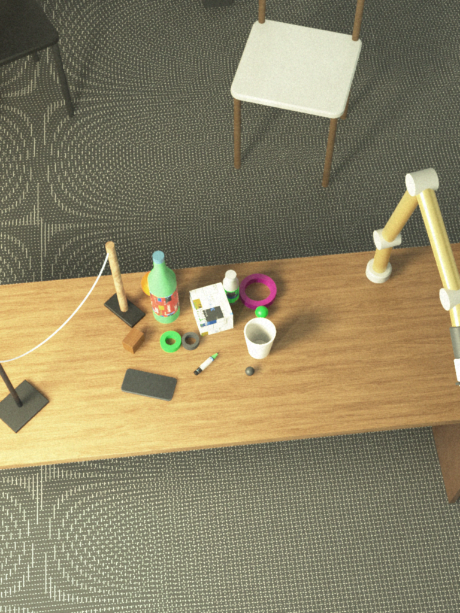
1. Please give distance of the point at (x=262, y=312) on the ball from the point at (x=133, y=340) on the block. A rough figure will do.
0.4 meters
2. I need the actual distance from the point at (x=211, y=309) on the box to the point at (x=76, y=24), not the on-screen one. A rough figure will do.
2.3 meters
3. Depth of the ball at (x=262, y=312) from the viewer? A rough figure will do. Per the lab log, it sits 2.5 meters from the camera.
2.5 meters
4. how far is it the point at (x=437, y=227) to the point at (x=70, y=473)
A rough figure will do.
1.7 meters
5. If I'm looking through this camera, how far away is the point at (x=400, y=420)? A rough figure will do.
2.4 meters
